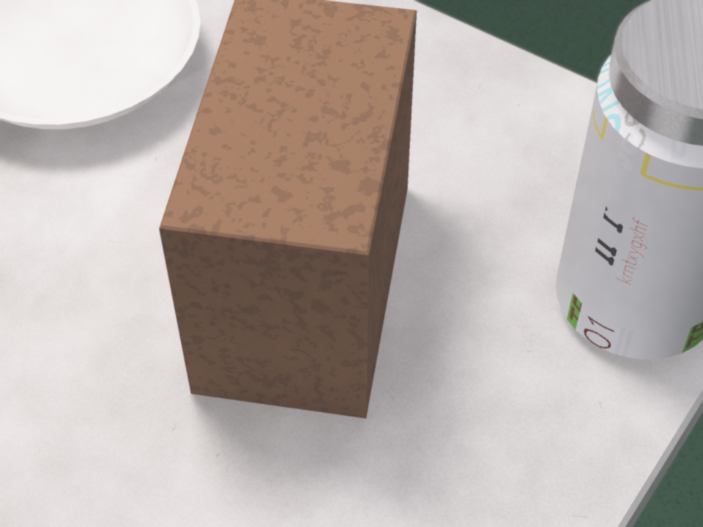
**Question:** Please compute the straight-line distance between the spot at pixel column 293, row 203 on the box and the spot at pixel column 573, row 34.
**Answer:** about 149.3 centimetres

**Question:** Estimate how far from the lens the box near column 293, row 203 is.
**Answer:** about 39 centimetres

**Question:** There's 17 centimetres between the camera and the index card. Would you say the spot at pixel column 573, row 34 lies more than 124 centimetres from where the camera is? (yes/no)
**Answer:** yes

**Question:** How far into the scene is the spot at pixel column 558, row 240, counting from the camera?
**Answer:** about 50.5 centimetres

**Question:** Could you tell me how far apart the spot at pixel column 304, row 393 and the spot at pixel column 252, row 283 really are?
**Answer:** about 6.3 centimetres

